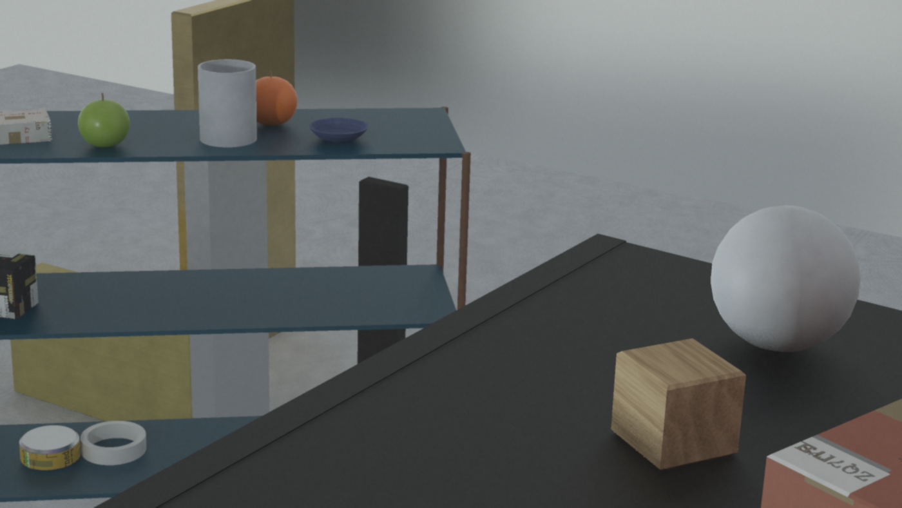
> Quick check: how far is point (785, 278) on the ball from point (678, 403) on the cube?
94 mm
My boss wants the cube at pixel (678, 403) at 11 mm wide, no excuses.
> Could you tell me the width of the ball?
55 mm
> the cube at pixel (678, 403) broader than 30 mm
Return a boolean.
True
